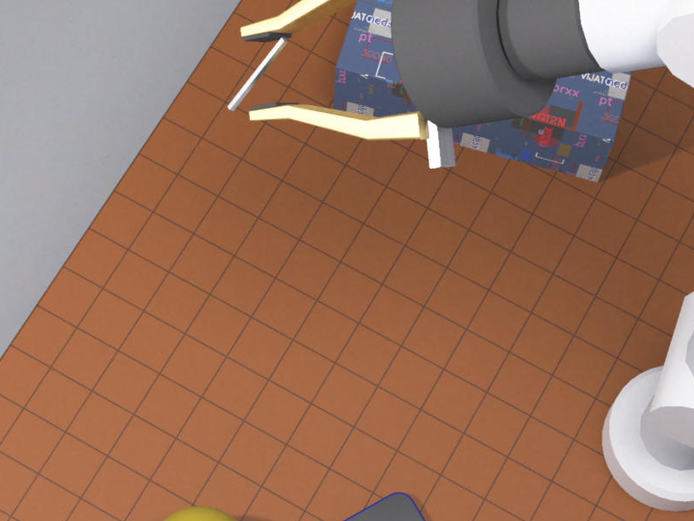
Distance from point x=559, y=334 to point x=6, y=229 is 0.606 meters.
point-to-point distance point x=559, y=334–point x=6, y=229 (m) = 0.606
